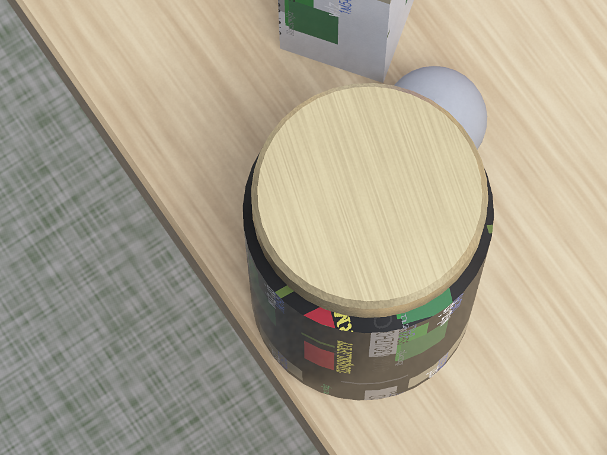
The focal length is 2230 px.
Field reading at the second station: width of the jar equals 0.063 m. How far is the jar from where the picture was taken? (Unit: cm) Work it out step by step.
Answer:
Actual size = 6.3 cm (from the question)
Opposite edges: (243, 208), (481, 273)
Size in pixels = √((481 − 243)² + (273 − 208)²) = 247 px
Distance from the camera = focal length × actual size / size in pixels = 2230 × 6.3 / 247 = 56.9 cm
